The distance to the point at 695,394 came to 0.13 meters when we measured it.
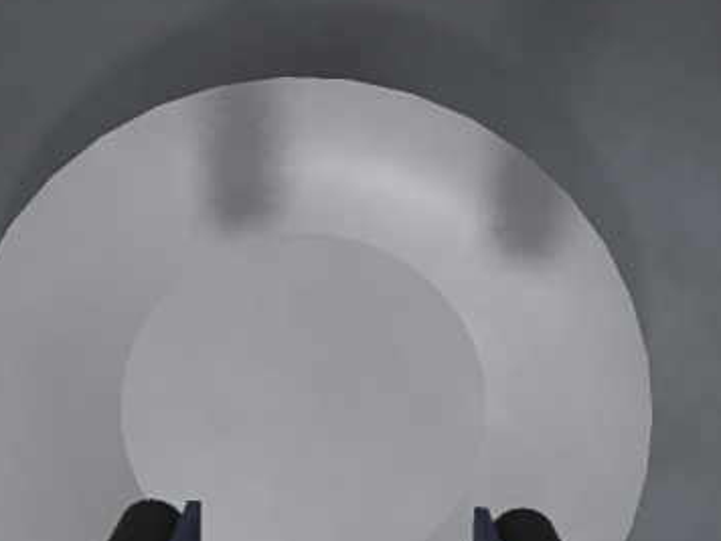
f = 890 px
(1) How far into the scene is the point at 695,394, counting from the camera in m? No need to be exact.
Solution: 0.13 meters
